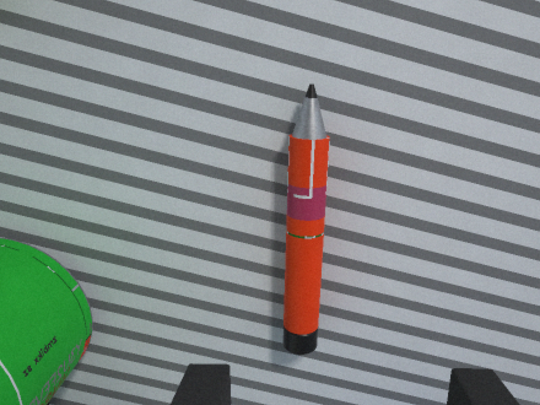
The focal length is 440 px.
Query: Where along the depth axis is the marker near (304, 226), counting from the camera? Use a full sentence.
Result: Along the camera's viewing axis, the marker near (304, 226) is 16.7 cm out.
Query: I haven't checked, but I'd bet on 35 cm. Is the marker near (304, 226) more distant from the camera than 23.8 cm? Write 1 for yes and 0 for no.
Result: 0
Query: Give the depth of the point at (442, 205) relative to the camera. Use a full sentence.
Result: Seen from the camera, the point at (442, 205) lies at a depth of 17.6 cm.
